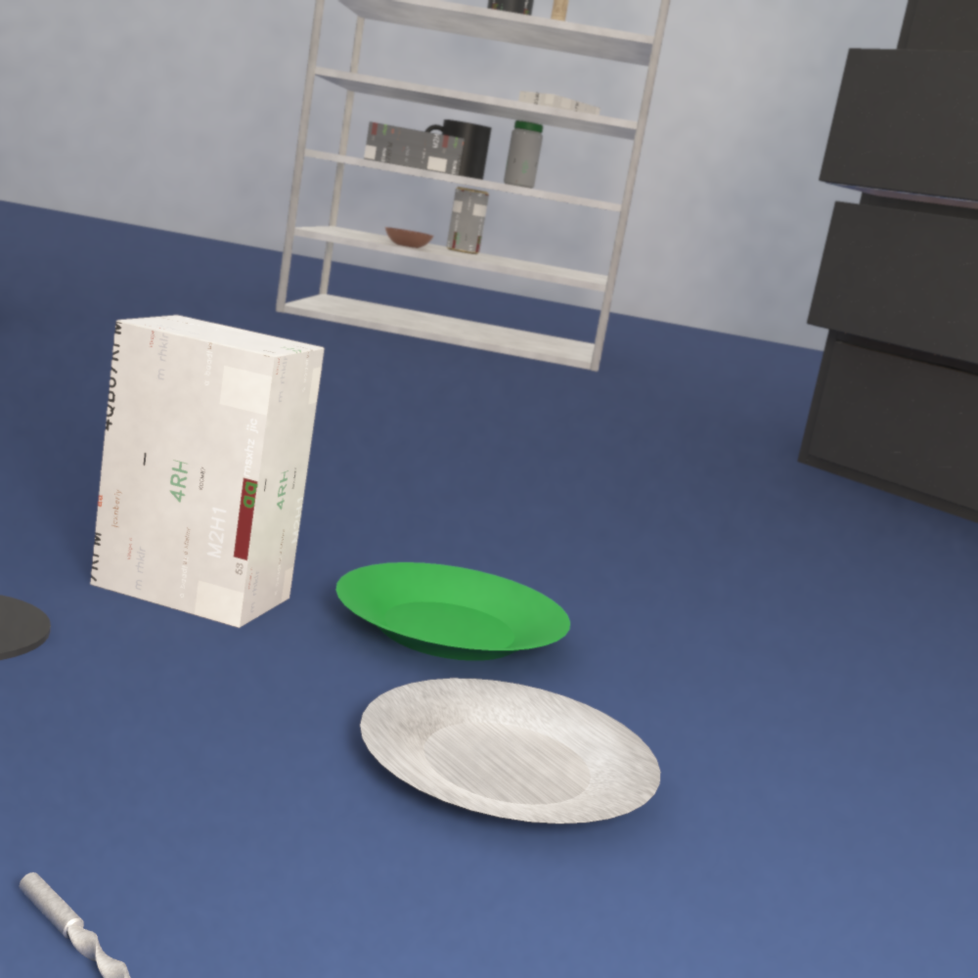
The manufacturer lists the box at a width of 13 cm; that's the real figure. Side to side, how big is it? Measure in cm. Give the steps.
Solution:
True span = 13.0 cm (as stated)
Answer: 13.0 cm
